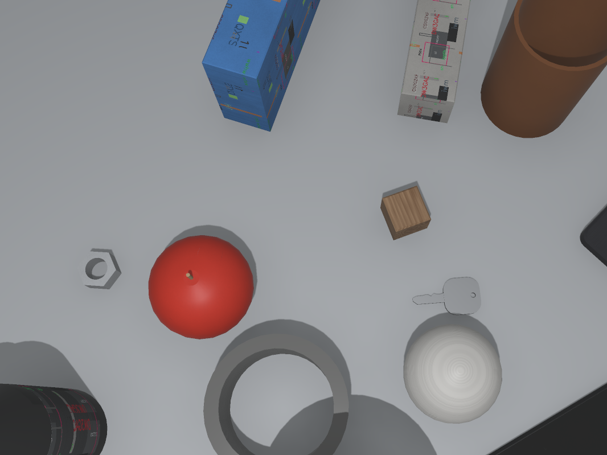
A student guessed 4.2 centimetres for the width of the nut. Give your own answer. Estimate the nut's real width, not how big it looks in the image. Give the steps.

Depth ≈ 50.6 cm
Edges: (83, 259), (114, 282)
Span in pixels = √((114 - 83)² + (282 - 259)²) = 39 px
Focal length ≈ 680 px
Physical span = depth × span in pixels / focal length = 50.6 × 39 / 680 = 2.9 cm
